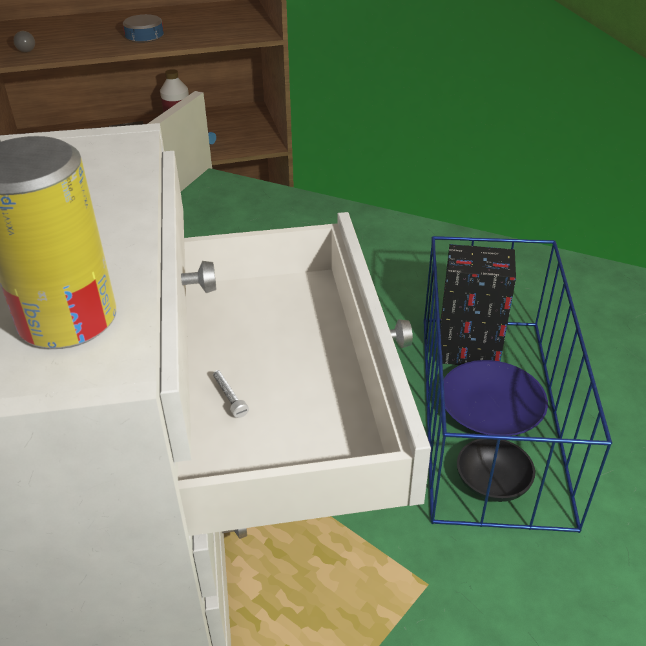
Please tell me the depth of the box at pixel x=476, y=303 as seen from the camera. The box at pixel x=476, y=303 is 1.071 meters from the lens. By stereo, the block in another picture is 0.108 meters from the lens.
1.071 meters

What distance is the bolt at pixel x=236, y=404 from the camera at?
about 0.677 meters

